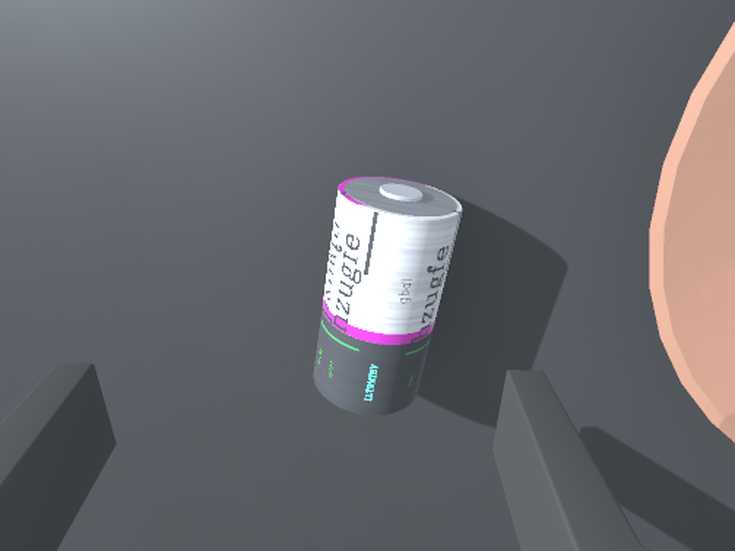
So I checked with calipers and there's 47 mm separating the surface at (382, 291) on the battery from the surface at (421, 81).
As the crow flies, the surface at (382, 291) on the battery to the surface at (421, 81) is 47 mm.
